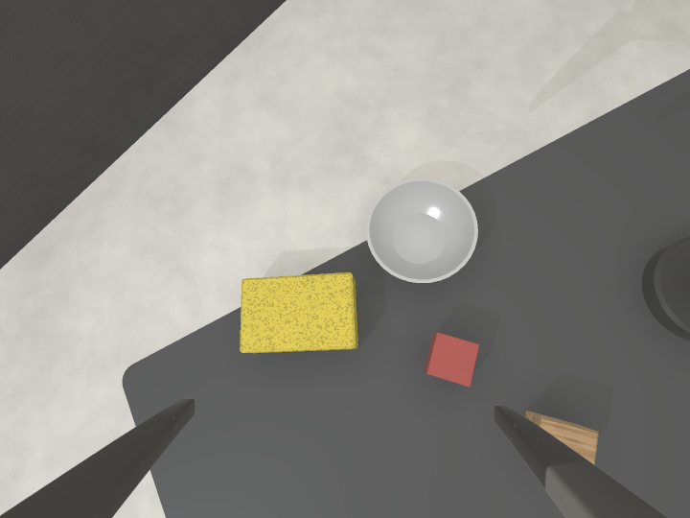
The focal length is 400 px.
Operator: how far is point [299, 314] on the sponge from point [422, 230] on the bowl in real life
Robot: 14 centimeters
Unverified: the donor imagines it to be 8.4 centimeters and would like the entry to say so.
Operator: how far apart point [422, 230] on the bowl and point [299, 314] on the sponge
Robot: 14 centimeters
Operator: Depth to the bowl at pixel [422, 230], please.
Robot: 38.3 centimeters
